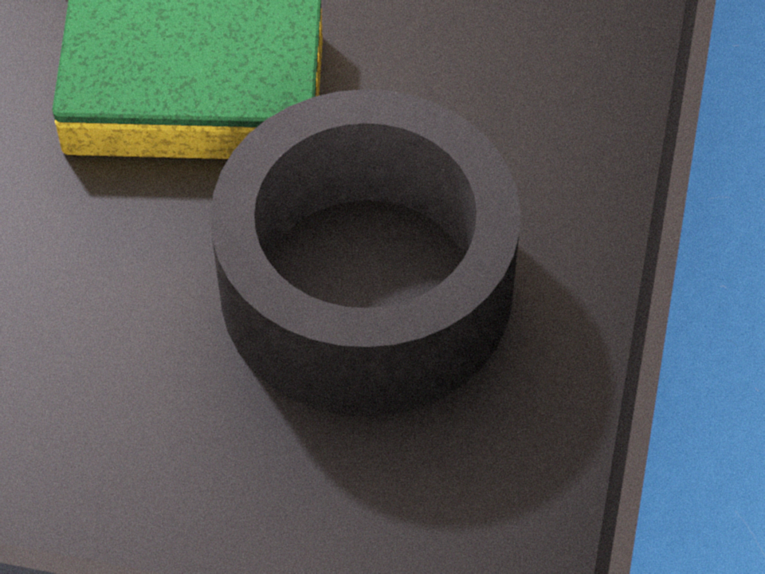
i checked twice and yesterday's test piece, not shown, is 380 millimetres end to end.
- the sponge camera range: 747 millimetres.
